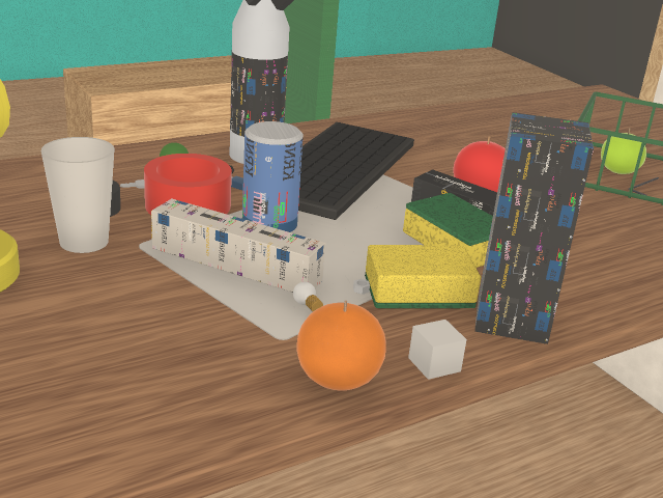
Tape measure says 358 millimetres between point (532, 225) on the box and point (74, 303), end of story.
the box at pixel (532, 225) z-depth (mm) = 627
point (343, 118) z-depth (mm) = 1106
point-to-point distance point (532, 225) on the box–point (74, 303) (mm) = 358
